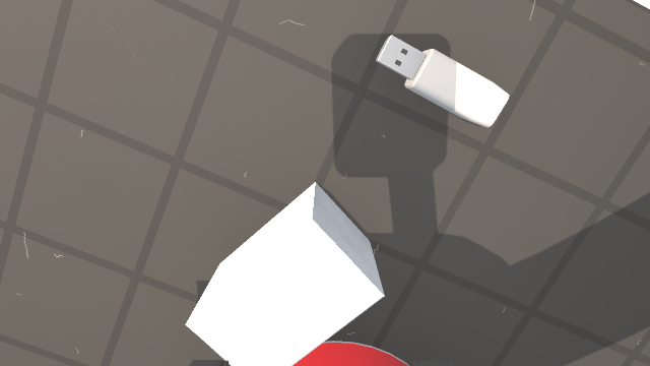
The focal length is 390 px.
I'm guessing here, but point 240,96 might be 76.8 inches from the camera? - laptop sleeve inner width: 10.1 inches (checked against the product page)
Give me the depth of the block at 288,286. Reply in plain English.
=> 4 inches or so.
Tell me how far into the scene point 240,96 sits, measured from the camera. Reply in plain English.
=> Maybe 5 inches.
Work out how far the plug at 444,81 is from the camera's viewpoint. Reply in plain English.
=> It's about 4.4 inches away.
